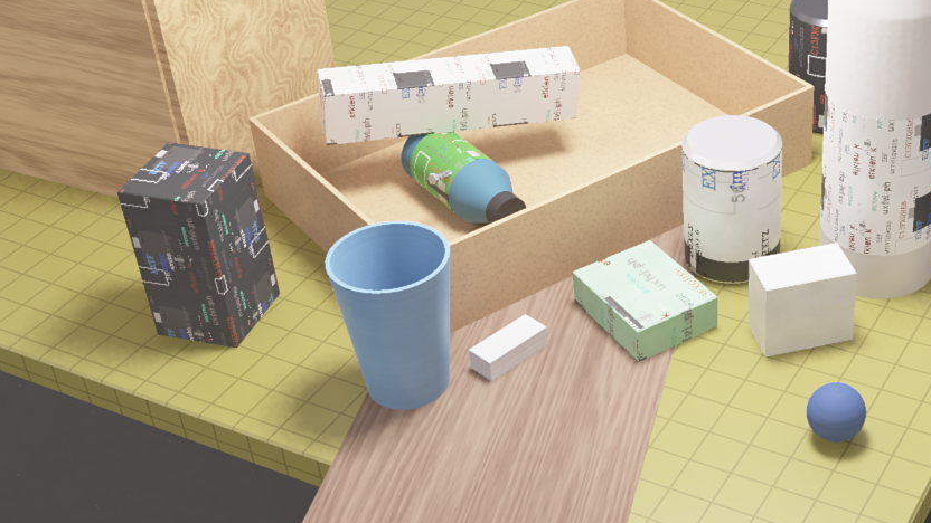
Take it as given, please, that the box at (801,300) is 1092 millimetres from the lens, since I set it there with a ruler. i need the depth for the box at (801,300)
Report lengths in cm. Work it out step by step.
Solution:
Distance from the camera: about 109.2 cm (given)
No estimate is needed, so the answer is 109.2 cm.
